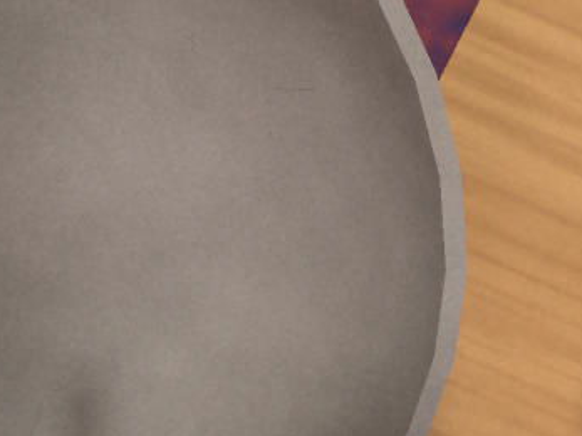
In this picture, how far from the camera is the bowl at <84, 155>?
approx. 0.18 m
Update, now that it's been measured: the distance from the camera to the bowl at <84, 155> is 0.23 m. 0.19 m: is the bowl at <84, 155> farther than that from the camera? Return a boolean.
true
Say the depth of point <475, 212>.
approx. 0.23 m
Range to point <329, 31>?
approx. 0.18 m
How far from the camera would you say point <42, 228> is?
approx. 0.24 m
